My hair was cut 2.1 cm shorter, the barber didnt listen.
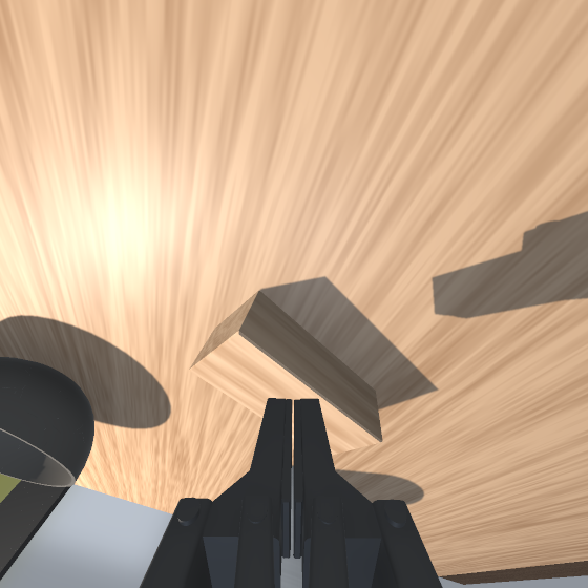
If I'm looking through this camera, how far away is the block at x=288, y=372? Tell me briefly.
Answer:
Estimated at 12.1 cm.
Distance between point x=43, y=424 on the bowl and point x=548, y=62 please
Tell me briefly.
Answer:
Just about 33.5 cm.
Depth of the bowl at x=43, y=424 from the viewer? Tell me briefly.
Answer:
It's roughly 18.1 cm from the lens.
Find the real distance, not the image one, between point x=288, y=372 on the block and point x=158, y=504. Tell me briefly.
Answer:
About 56.7 cm apart.
